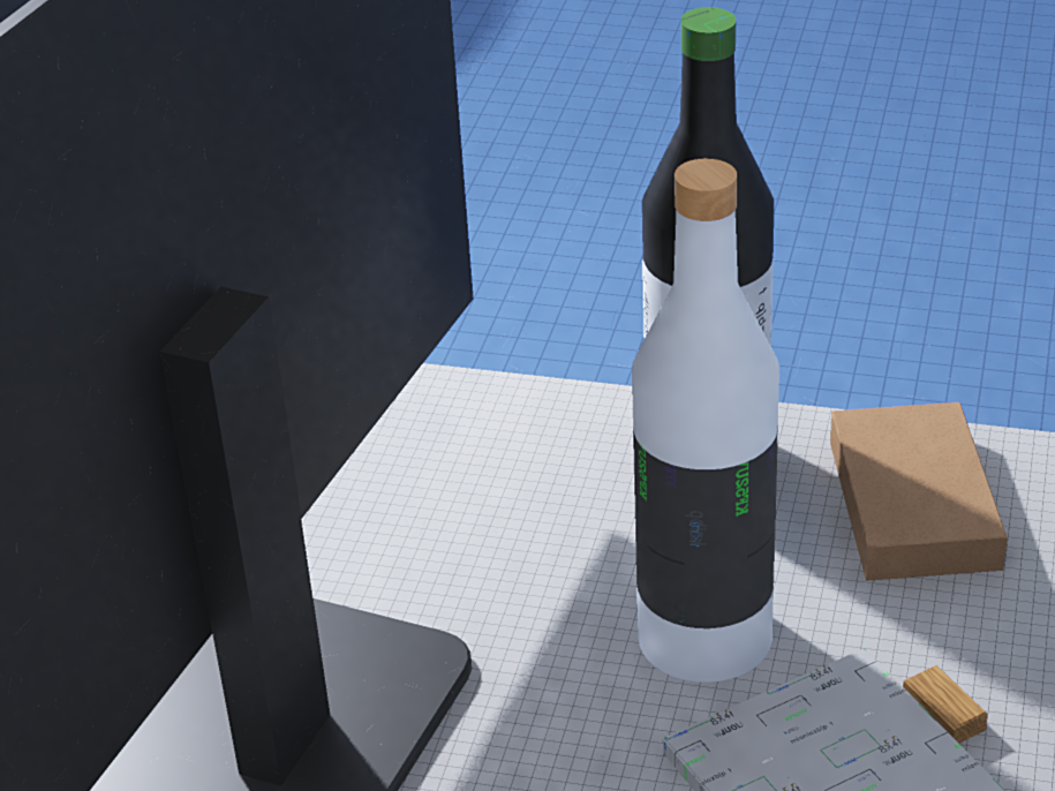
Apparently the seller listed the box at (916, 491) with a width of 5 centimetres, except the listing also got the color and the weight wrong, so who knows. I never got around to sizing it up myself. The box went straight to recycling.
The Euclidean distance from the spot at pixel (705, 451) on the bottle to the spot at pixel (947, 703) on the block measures 20 centimetres.
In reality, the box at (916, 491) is 9 centimetres wide.
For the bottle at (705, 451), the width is 7 centimetres.
